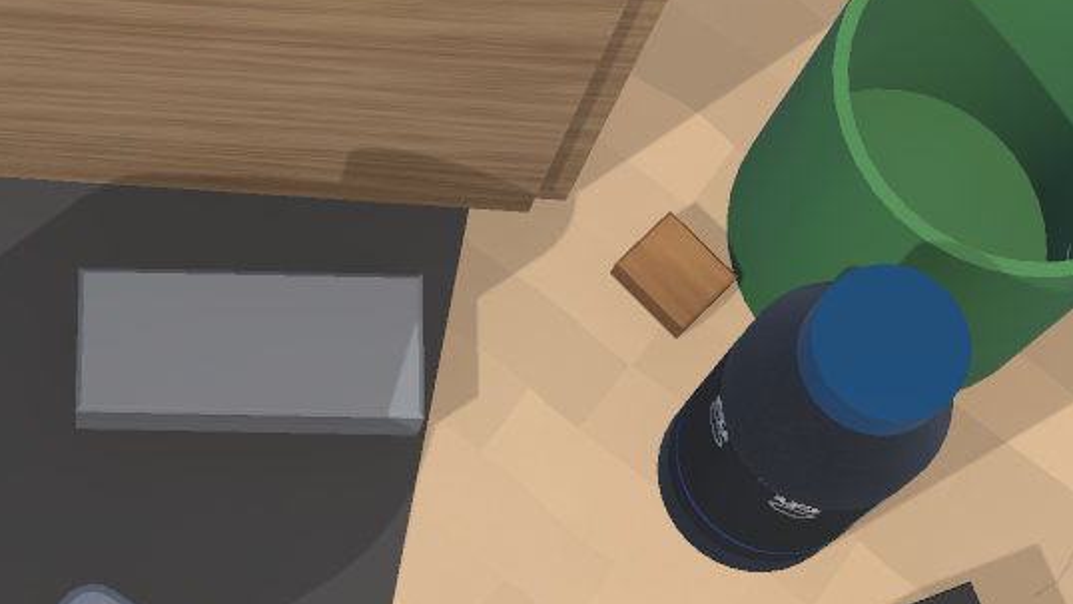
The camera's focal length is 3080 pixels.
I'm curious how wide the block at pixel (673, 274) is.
2.1 centimetres.

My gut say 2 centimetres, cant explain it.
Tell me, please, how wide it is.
2.1 centimetres.

